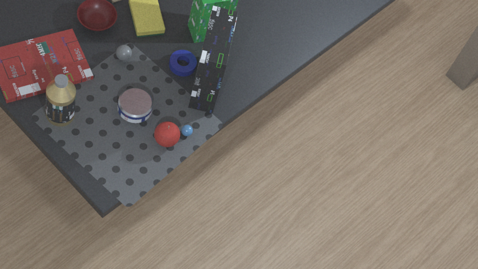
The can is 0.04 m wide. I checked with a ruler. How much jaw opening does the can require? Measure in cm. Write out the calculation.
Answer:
Actual span = 4.0 cm (given)
No estimate is needed, so the answer is 4.0 cm.
